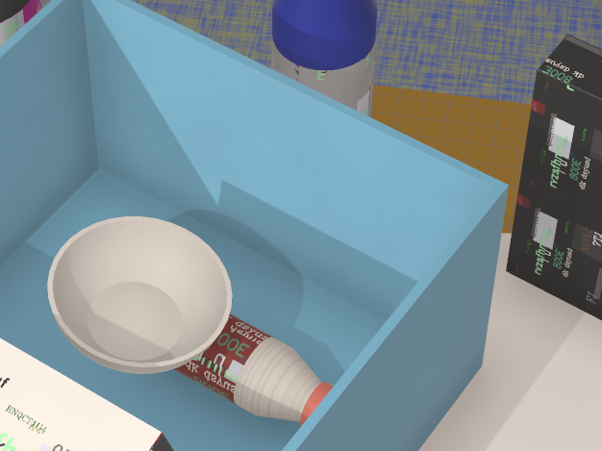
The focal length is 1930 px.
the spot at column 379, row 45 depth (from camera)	2.48 m
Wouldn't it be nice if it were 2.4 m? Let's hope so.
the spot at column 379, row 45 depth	2.48 m
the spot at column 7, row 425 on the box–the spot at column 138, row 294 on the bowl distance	0.2 m
